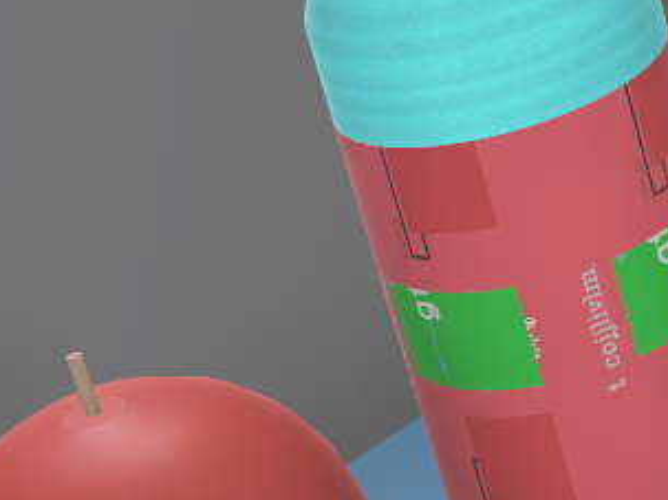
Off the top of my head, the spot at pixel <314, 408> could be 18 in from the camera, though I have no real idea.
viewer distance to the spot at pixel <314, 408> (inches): 25.9
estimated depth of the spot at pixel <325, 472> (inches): 21.4
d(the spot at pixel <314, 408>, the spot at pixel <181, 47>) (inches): 3
